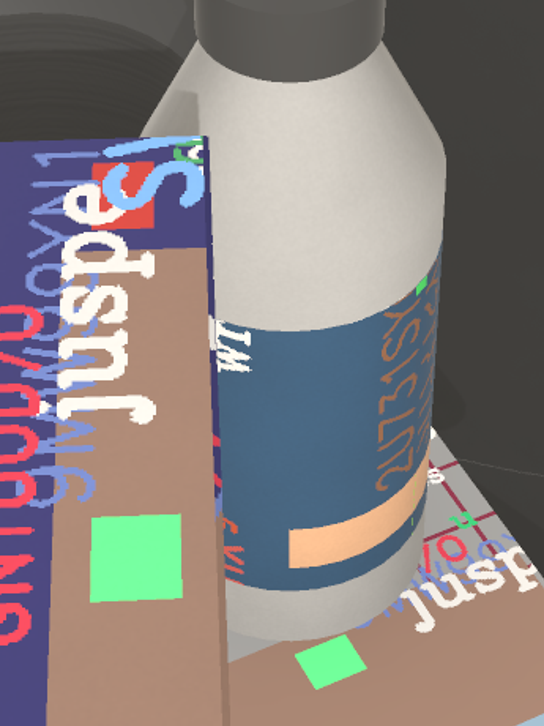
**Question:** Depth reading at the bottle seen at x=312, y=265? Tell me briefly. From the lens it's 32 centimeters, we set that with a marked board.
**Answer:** I'll go with the given 32 centimeters.

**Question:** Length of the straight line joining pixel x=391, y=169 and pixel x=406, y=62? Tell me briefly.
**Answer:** 47 centimeters

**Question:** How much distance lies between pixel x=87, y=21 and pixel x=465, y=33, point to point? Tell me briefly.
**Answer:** It comes to 34 centimeters.

